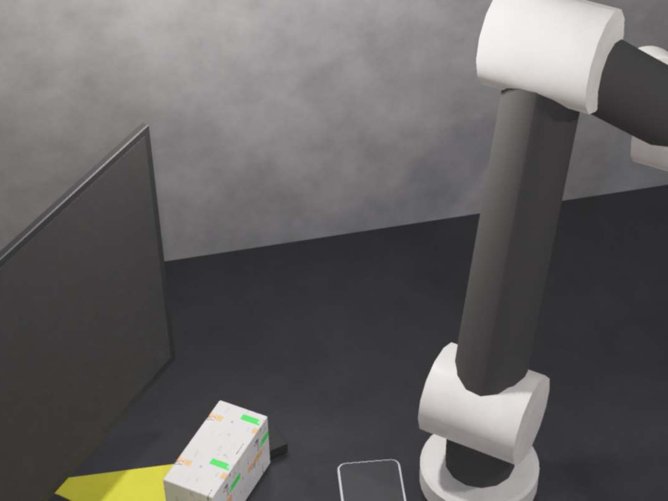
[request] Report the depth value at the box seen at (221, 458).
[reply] 1.68m.
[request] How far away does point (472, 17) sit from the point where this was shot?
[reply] 1.91m.
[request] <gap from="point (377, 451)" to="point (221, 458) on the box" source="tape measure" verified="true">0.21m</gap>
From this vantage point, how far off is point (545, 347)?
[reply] 1.92m.
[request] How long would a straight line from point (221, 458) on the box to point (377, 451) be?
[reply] 0.21m.
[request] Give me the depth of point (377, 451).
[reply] 1.79m.
